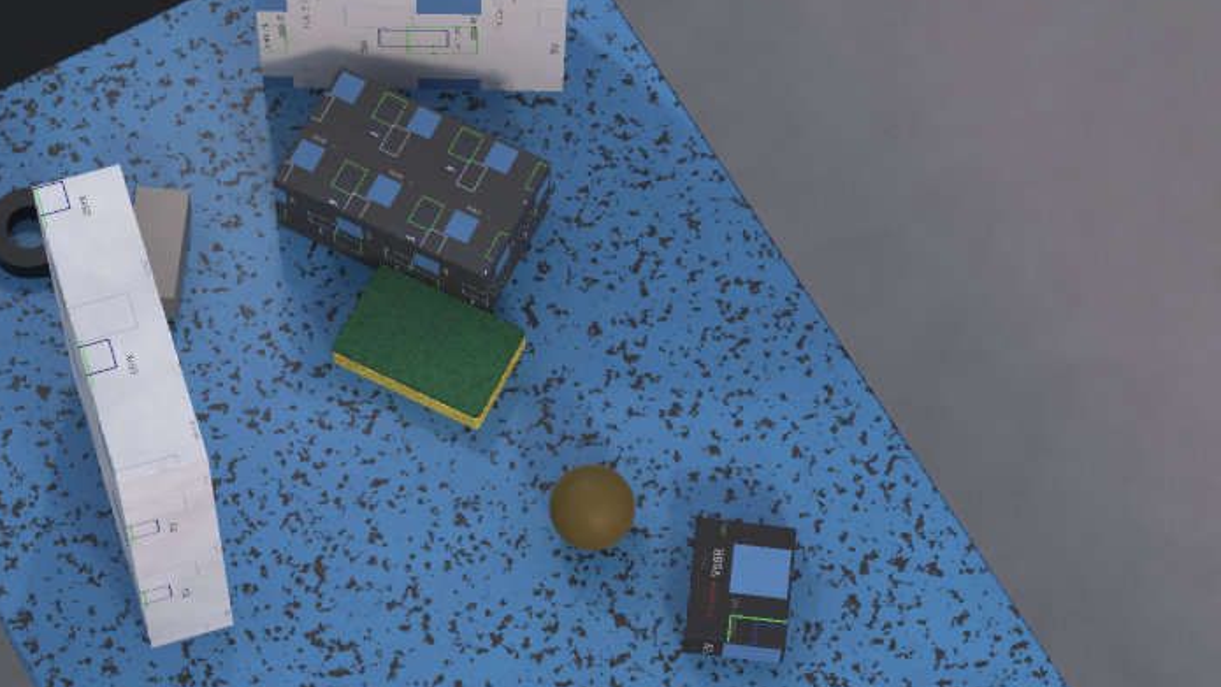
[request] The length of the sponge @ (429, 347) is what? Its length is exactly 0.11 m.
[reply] 0.11 m
